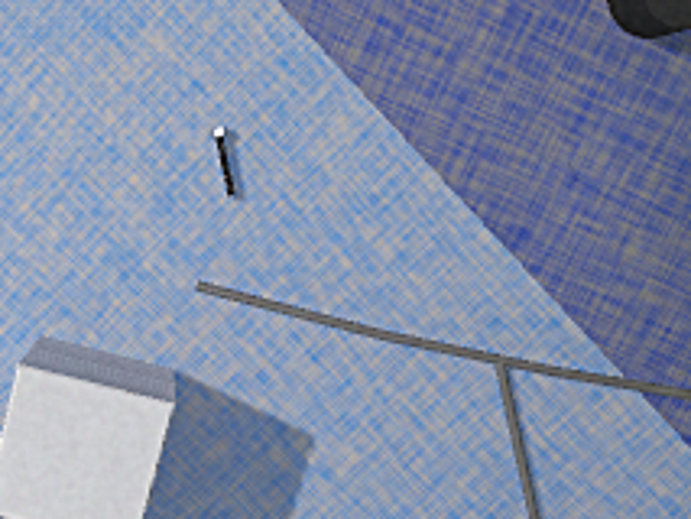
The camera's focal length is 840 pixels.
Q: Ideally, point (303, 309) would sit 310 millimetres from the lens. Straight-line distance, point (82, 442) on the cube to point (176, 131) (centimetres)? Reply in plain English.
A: The distance from point (82, 442) on the cube to point (176, 131) is 9.4cm.
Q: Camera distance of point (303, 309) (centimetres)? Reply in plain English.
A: The range from the camera to point (303, 309) is 25.3cm.
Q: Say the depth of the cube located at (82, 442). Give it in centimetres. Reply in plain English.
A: The camera sees the cube located at (82, 442) at a depth of 20.4cm.
